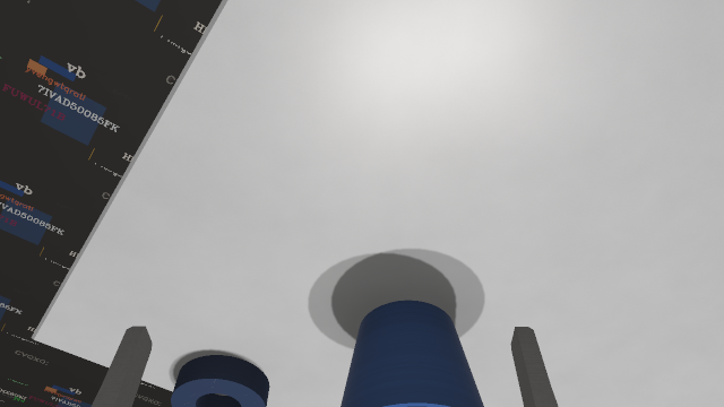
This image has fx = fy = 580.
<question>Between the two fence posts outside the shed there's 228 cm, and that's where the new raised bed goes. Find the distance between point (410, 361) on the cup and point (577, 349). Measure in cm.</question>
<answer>14.1</answer>
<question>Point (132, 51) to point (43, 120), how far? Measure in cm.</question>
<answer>27.8</answer>
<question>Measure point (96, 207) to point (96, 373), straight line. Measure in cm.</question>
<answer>68.7</answer>
